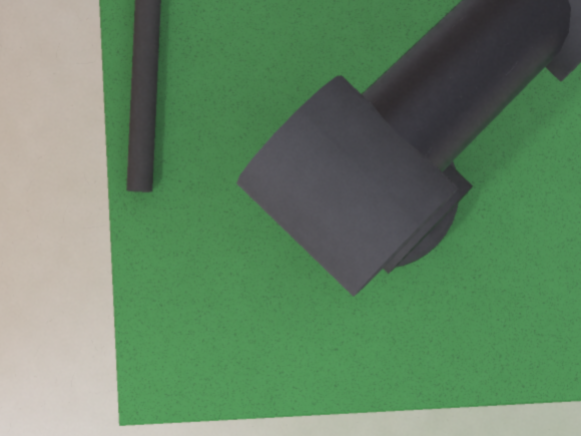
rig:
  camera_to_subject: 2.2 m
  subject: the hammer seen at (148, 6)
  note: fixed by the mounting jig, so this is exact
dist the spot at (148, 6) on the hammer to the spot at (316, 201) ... 0.6 m
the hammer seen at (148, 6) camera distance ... 2.2 m
